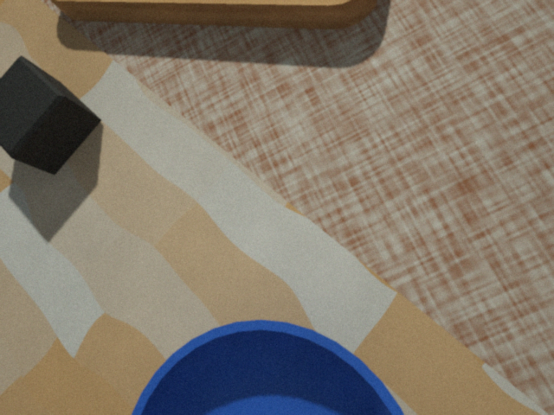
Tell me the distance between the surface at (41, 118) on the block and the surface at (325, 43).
~117 millimetres
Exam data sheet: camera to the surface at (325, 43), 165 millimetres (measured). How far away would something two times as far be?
330 millimetres
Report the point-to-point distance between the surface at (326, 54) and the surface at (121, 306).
~129 millimetres
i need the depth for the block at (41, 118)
~160 millimetres
